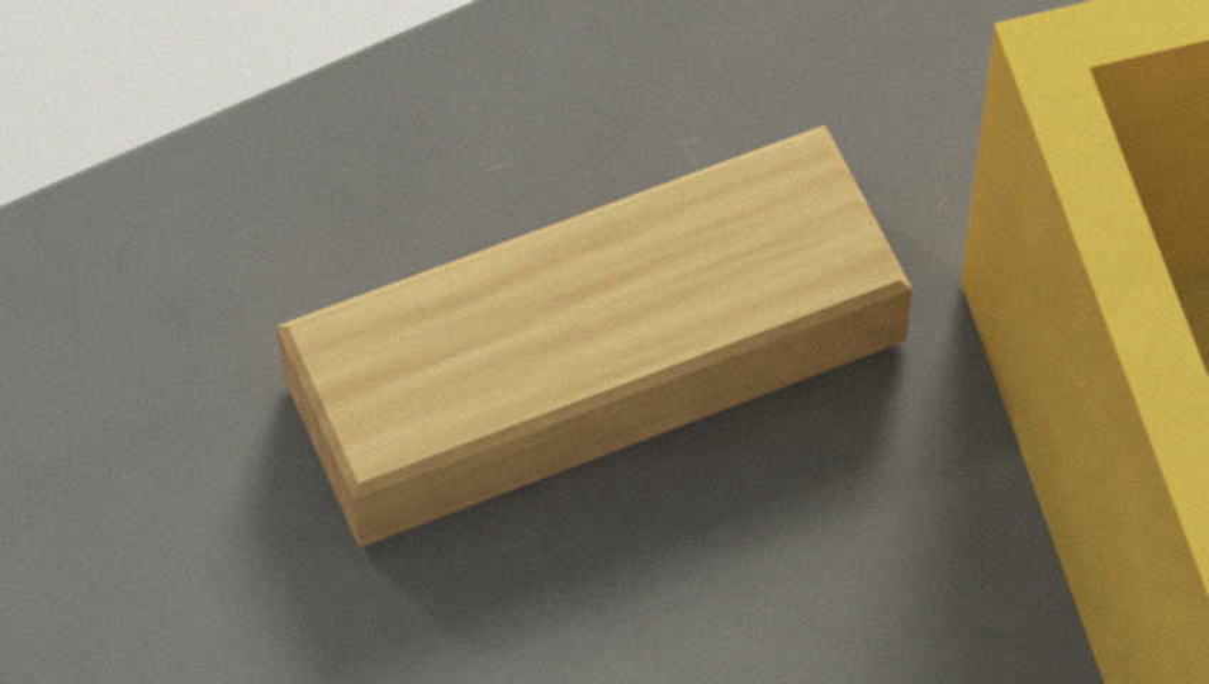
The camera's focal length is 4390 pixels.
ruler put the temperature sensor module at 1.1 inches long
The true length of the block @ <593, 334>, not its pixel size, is 3.7 inches.
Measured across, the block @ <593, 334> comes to 1.4 inches.
